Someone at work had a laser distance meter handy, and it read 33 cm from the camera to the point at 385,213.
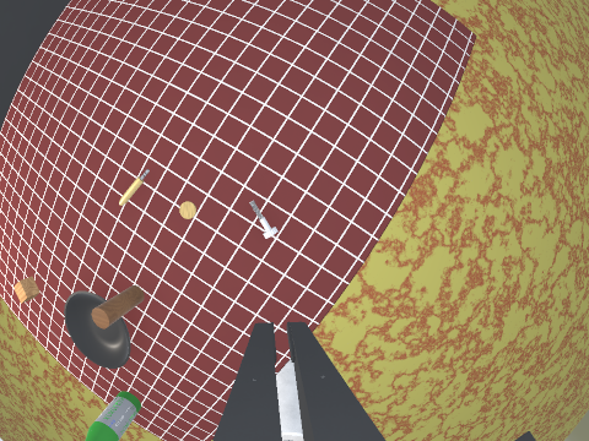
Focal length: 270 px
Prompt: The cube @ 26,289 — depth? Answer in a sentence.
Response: In camera coordinates, the cube @ 26,289 has a depth of 29.6 cm.

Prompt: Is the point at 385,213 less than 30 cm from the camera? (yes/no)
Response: no

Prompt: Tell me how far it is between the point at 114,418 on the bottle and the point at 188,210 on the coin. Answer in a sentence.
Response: The point at 114,418 on the bottle and the point at 188,210 on the coin are 37 cm apart.

